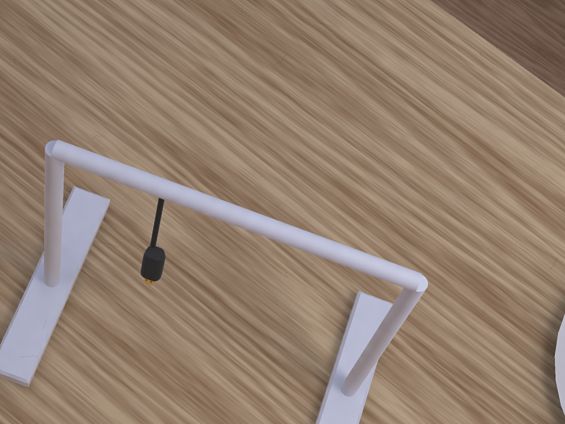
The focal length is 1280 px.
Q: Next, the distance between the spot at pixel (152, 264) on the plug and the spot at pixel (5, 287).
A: 16.3 centimeters
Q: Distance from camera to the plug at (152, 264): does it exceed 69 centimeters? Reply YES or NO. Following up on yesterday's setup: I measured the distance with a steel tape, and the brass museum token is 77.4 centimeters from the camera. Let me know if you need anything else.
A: YES
